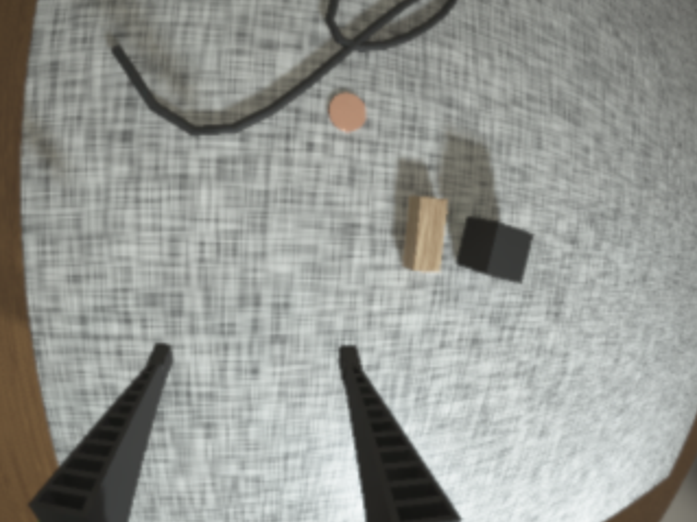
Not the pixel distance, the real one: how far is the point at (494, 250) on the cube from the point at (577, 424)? 29.2 centimetres
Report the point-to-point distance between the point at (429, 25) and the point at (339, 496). 35 centimetres
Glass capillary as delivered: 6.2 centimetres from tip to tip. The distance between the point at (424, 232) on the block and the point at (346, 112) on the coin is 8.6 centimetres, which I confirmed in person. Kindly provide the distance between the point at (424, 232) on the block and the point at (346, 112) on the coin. 8.6 centimetres
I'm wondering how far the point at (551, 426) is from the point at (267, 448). 29.6 centimetres
